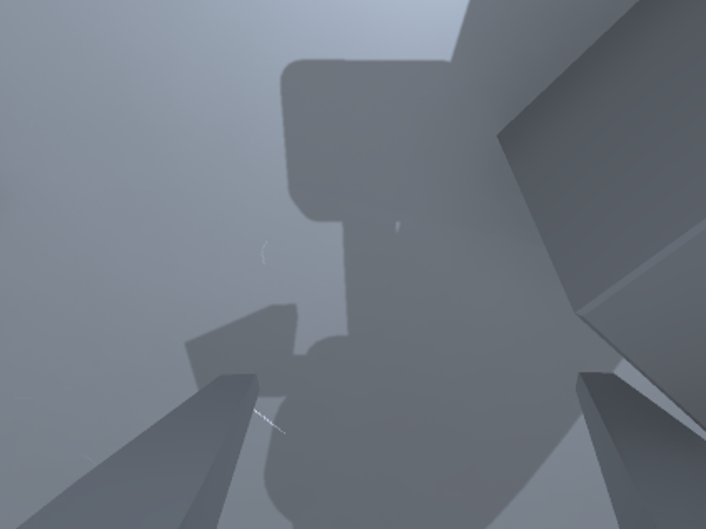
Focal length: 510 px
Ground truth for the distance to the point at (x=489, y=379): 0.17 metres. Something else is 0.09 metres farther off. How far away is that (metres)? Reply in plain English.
That would be 0.26 metres.

